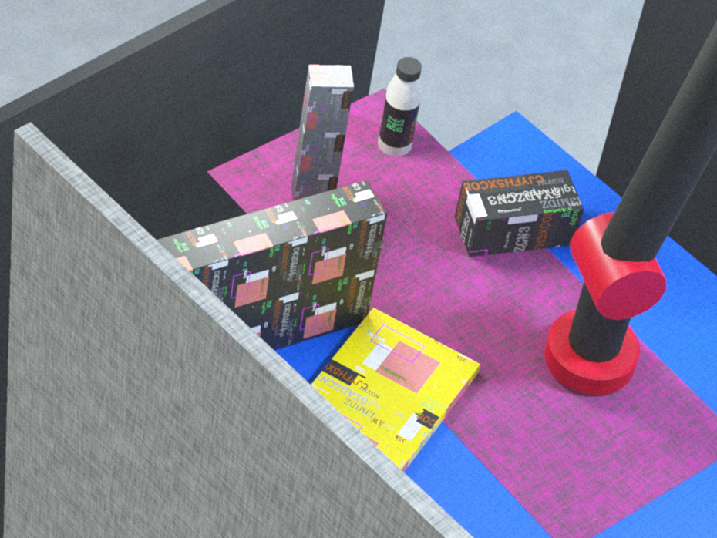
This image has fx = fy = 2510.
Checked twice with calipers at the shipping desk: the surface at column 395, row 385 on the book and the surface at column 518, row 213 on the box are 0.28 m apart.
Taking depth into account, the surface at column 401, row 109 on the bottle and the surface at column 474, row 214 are 0.17 m apart.
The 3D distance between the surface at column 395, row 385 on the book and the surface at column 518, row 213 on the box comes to 0.28 m.
